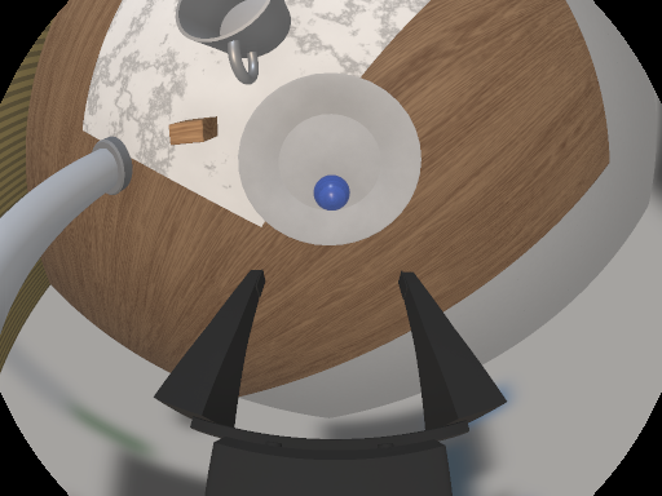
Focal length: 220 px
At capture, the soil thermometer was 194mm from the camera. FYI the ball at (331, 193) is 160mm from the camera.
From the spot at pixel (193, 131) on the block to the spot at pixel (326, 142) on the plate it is 104mm.
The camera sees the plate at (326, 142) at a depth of 163mm.
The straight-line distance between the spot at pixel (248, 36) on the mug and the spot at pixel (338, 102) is 81mm.
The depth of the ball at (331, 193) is 160mm.
